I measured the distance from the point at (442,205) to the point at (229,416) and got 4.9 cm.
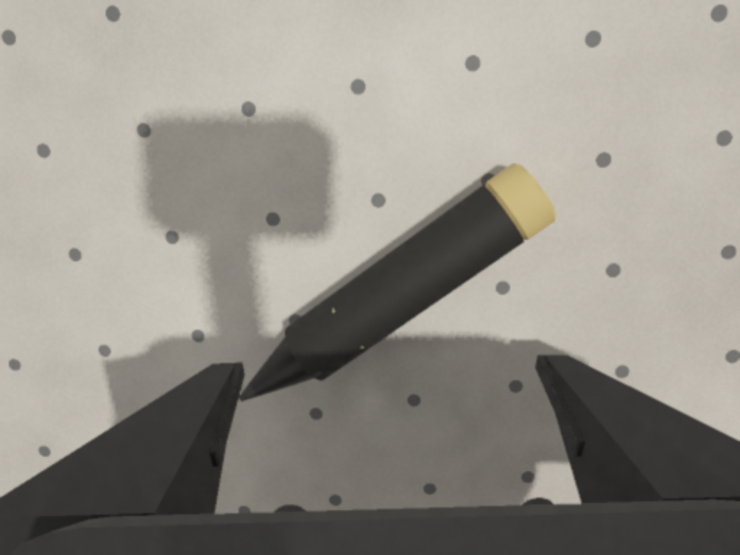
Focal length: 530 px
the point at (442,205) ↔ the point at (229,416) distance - 4.9 cm.
